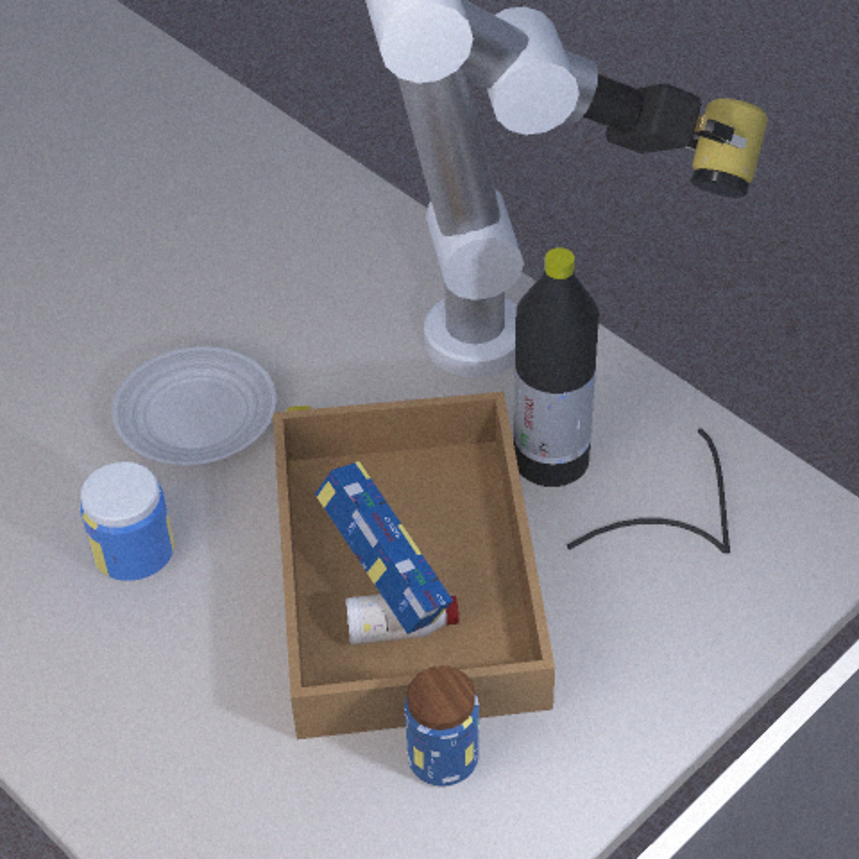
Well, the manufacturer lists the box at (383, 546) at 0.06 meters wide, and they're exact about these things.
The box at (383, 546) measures 0.06 meters across.
